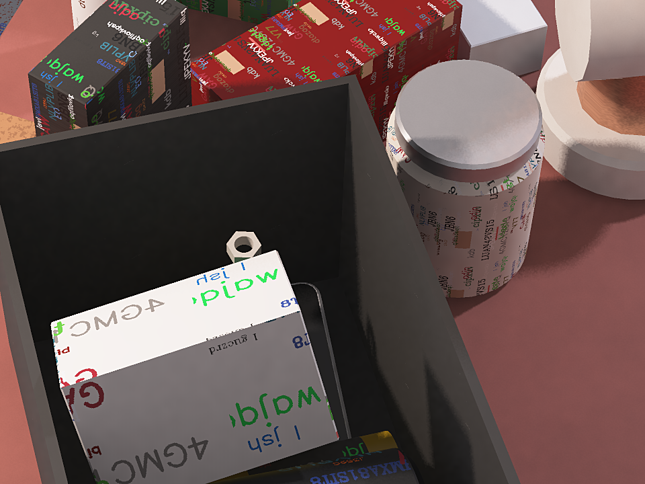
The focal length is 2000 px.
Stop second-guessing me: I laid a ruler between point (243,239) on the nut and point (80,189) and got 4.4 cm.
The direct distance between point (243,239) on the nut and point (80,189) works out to 4.4 cm.
